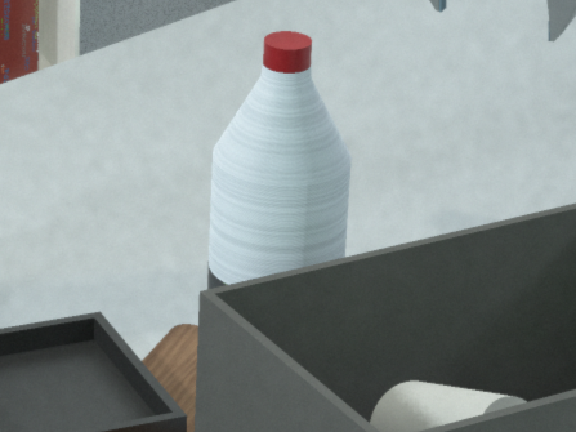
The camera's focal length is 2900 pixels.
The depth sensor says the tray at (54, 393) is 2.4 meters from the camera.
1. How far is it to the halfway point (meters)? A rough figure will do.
1.2
